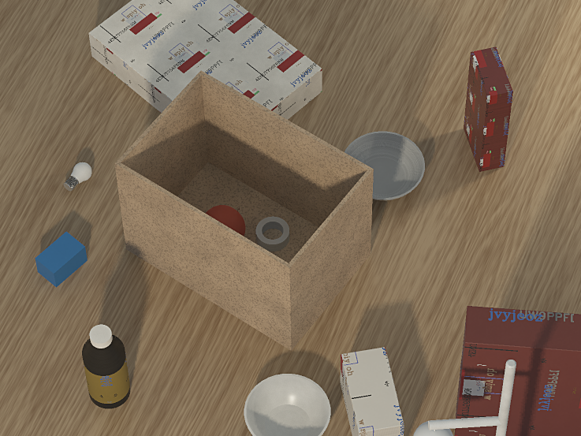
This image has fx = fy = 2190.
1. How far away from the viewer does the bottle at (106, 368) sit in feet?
9.8 feet.
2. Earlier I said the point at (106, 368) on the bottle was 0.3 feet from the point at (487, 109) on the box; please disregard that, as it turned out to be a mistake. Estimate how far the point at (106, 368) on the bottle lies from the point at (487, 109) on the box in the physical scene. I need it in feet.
2.2 feet.
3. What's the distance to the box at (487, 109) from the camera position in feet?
10.4 feet.
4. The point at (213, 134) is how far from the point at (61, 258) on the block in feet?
1 foot.
